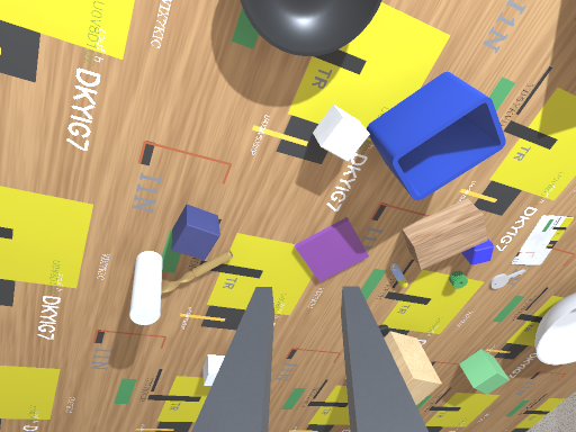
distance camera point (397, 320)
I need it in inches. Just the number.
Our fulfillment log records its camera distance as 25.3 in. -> 25.3
